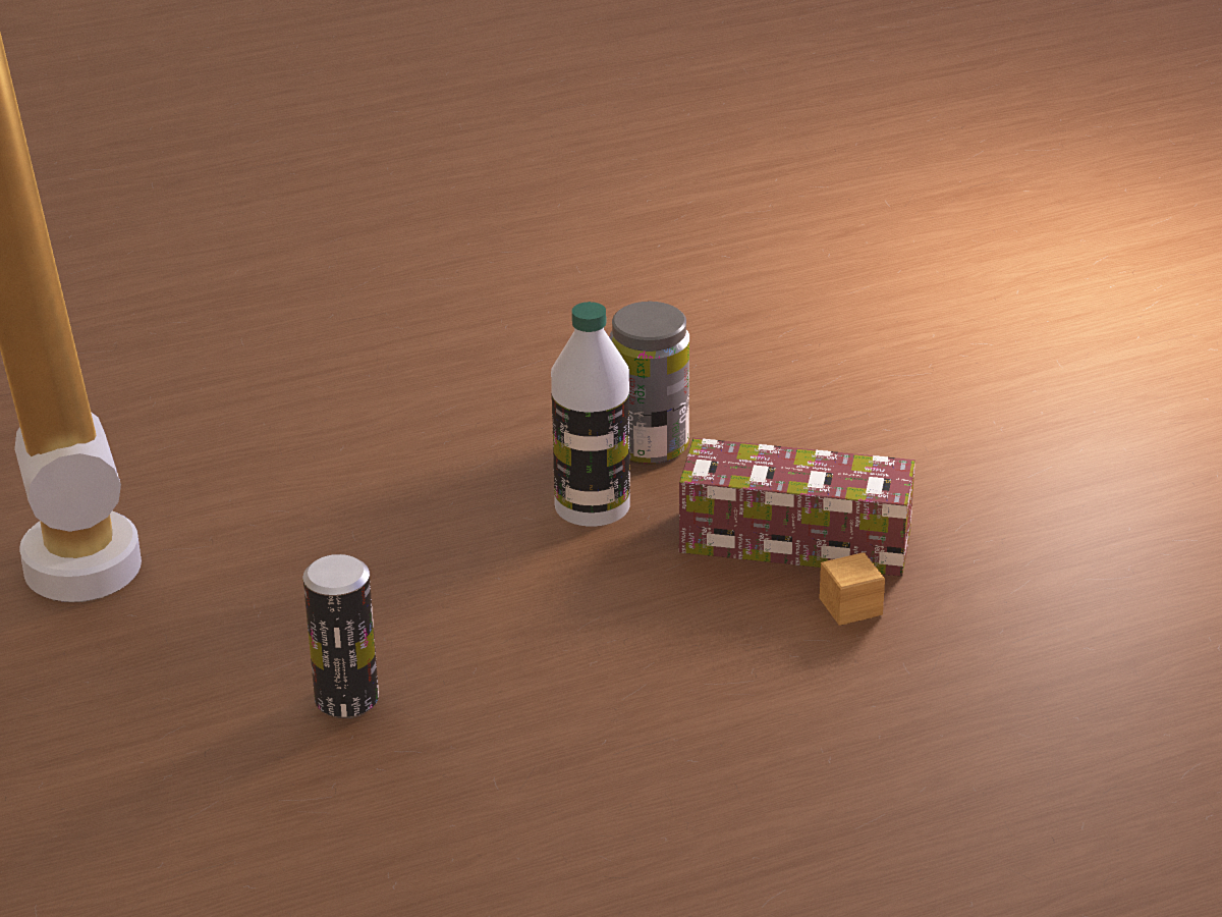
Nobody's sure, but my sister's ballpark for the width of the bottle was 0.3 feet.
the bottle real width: 0.2 feet
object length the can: 0.5 feet
